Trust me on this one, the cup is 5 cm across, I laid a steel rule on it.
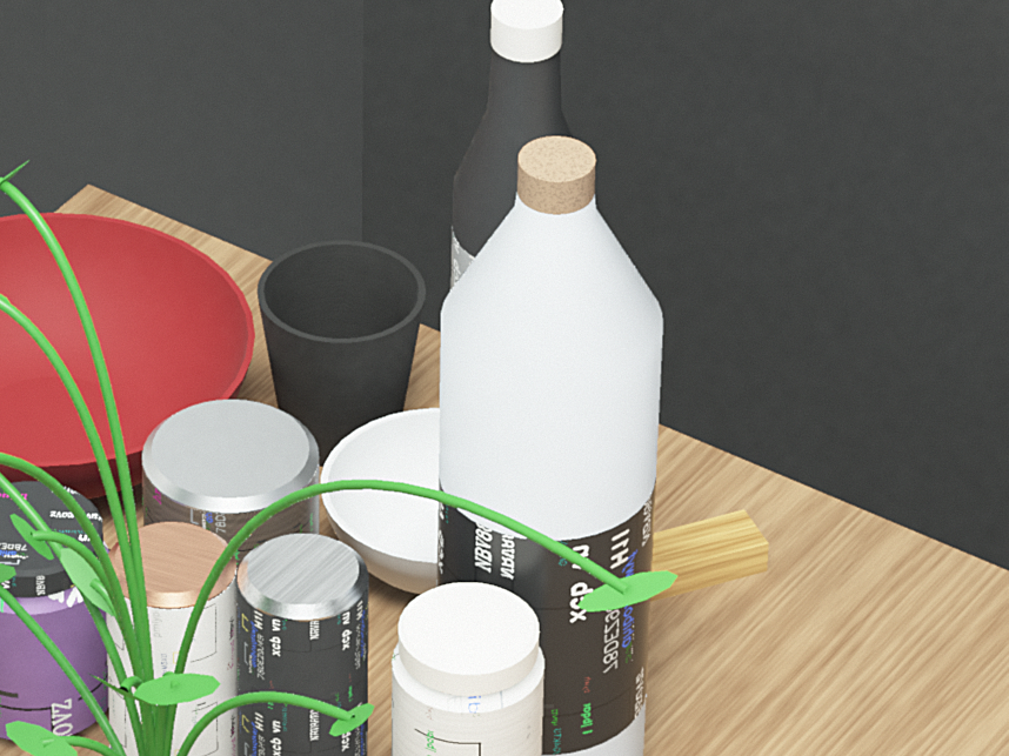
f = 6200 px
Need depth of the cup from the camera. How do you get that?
Real size ≈ 5.0 cm (as stated)
Opposite edges: (269, 363), (416, 336)
Size in pixels = √((416 − 269)² + (363 − 336)²) = 149 px
Distance = focal length × real size ÷ size in pixels = 6200 × 5.0 ÷ 149 = 208.1 cm
